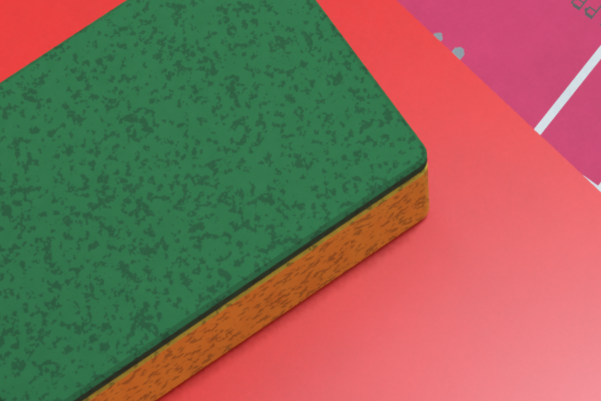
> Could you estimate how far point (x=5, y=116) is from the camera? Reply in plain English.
About 64.1cm from the camera.
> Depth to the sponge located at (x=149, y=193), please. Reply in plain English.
I'd estimate 63.4cm.
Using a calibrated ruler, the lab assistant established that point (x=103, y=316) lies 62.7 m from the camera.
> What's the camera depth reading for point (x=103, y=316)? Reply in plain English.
It looks closer to 62.7cm, so I'd double-check that 62.7 m.
